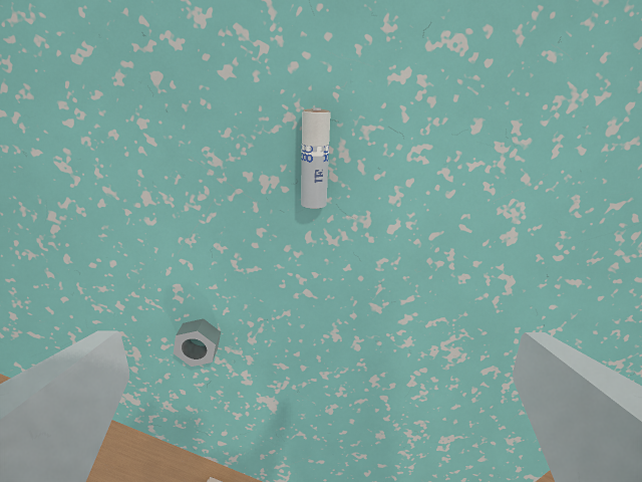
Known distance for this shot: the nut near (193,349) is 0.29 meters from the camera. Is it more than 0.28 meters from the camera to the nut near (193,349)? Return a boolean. True
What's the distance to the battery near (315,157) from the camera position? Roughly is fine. 0.22 meters
